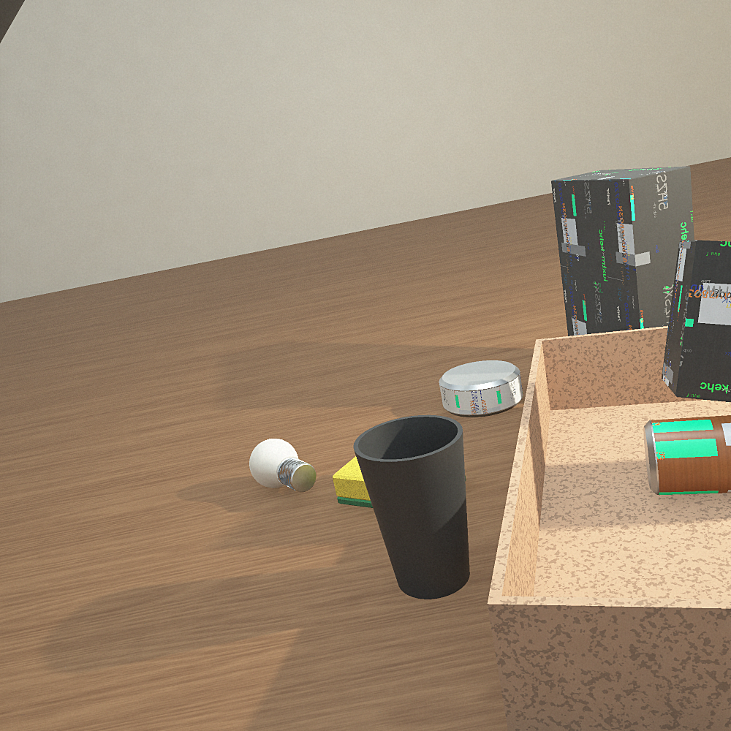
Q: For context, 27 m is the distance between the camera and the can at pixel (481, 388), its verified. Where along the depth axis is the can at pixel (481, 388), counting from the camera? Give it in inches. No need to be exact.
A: Roughly 27 in. The 27 m figure must have the wrong number or unit.
